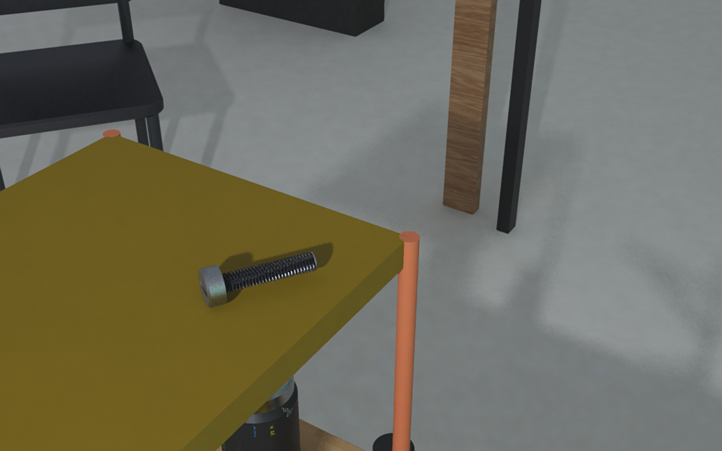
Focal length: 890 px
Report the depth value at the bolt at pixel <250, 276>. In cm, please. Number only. 41.7
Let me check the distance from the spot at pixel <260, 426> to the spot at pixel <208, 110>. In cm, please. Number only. 239.8
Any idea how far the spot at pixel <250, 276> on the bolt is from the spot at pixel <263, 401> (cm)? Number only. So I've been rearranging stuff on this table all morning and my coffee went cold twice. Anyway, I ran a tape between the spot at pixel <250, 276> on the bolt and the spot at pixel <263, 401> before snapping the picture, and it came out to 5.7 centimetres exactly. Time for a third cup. 5.7
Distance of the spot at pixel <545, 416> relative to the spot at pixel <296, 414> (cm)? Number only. 111.3
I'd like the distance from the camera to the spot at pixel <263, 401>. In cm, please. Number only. 35.9
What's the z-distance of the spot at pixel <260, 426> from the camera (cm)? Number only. 61.4
